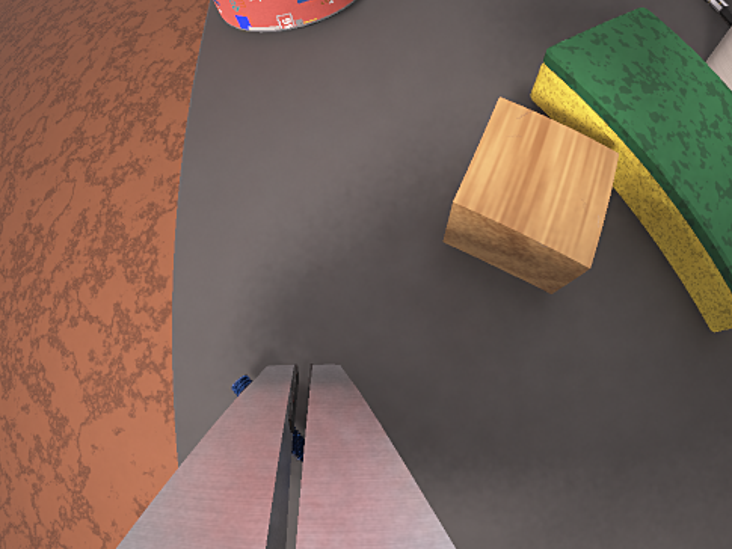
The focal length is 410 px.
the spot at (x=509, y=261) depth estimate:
99 mm.
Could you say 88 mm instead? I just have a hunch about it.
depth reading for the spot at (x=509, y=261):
99 mm.
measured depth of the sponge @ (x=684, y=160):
86 mm.
